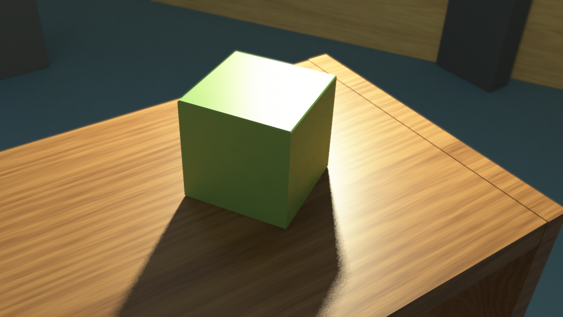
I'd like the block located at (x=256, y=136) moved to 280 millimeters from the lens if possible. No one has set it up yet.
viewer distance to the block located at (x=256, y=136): 270 millimeters
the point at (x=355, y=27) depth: 2931 millimeters
